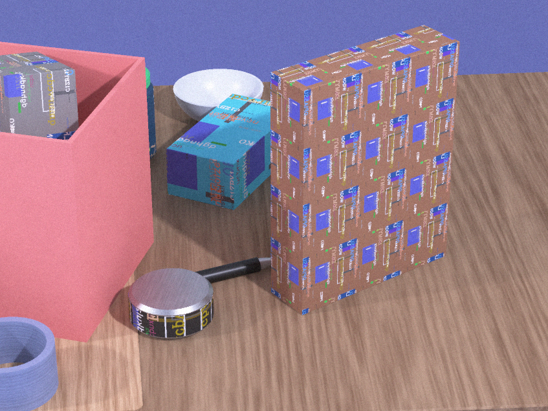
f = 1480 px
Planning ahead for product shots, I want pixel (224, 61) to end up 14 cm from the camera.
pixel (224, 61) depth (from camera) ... 422 cm.
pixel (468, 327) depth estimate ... 148 cm.
